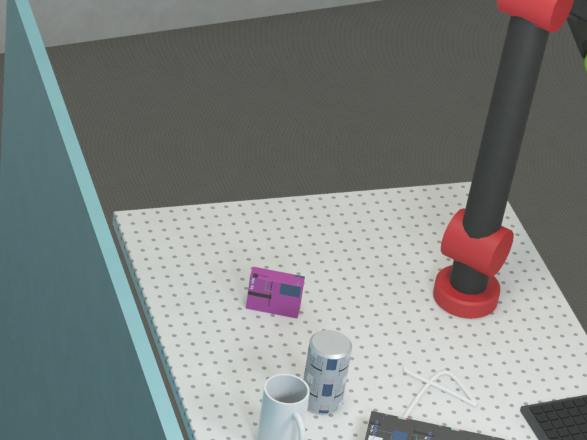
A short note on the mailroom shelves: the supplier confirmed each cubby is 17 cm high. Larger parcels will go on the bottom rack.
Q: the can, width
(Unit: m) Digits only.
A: 0.06
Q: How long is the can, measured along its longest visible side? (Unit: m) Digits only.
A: 0.13
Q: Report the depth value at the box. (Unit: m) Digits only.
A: 3.44
